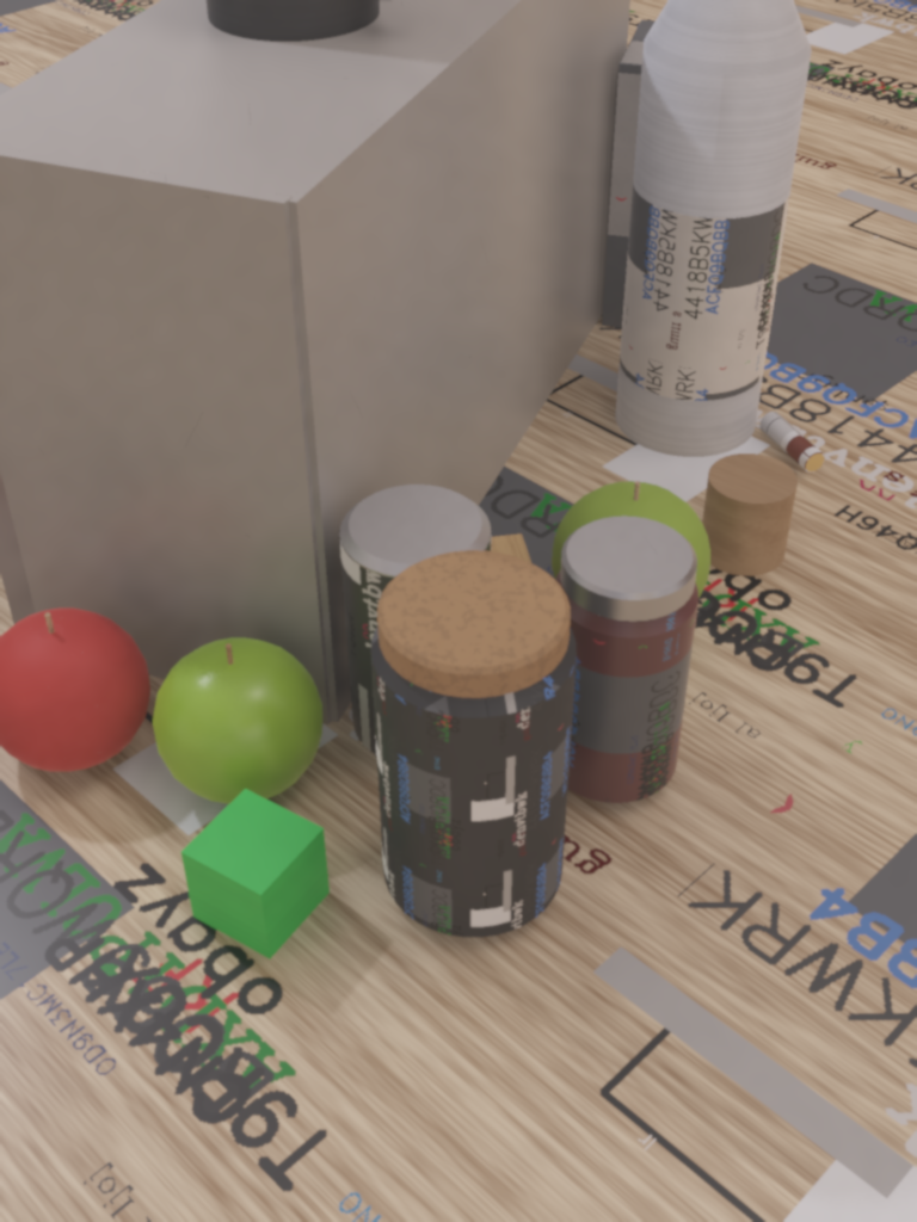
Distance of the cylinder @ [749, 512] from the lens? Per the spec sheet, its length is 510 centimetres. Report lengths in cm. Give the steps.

510 centimetres can't be right, so I'll go by the picture.
Real size ≈ 6.7 cm
Opposite edges: (736, 574), (756, 454)
Size in pixels = √((756 − 736)² + (574 − 454)²) = 122 px
Focal length ≈ 1460 px
Distance from the camera = focal length × real size ÷ size in pixels = 1460 × 6.7 ÷ 122 = 80.2 cm
